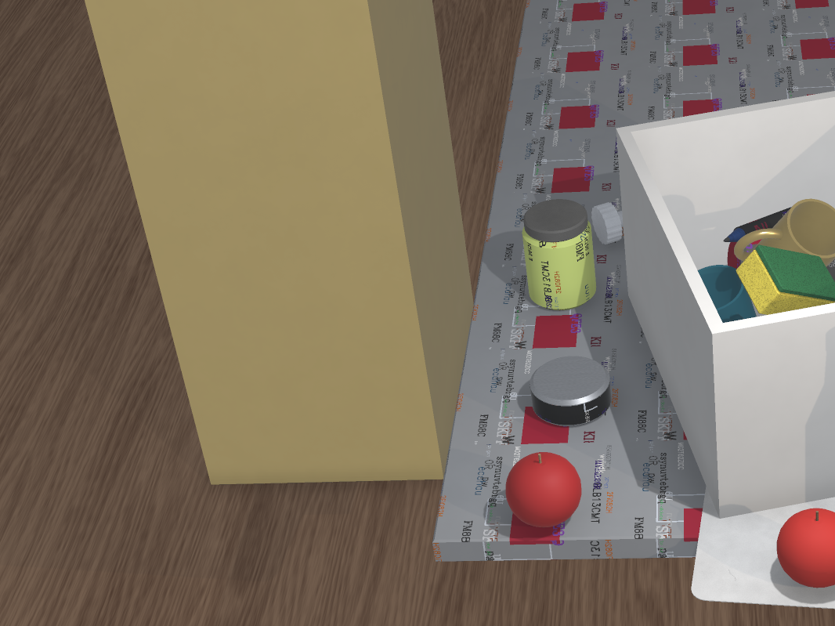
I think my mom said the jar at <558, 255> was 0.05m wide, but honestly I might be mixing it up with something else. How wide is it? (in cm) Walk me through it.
Distance ~ 193.6 cm
Edges: (525, 257), (592, 251)
Size in pixels = sqrt((592 - 525)**2 + (257 - 251)**2) = 67 px
Focal length ~ 1710 px
Physical size = distance * size in pixels / focal length = 193.6 * 67 / 1710 = 7.6 cm
